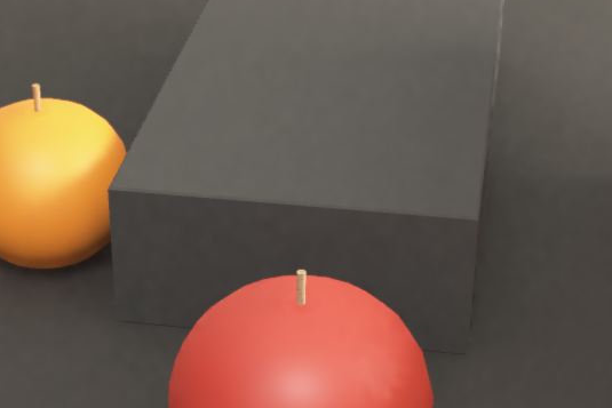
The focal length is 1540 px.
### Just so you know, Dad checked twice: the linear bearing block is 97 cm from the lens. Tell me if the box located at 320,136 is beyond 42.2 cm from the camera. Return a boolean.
true

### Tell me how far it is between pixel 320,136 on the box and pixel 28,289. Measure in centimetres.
12.3 cm

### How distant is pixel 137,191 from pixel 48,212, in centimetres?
4.3 cm

